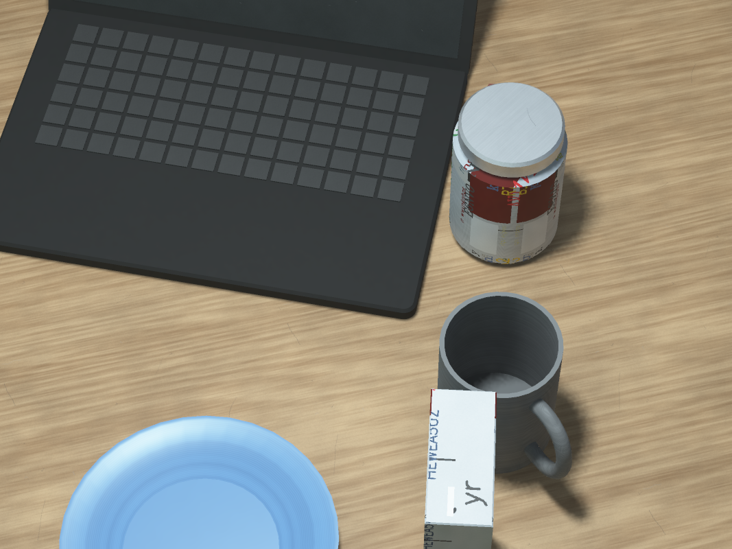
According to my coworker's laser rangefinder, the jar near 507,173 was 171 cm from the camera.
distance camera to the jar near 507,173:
171 cm
